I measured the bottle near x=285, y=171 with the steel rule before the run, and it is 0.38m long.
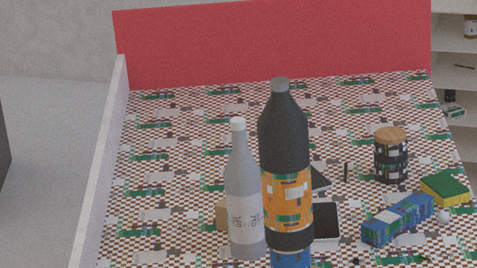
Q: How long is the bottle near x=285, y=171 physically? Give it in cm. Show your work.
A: Physical span ≈ 38.0 cm, as given
There's nothing to calculate: the length is 38.0 cm.
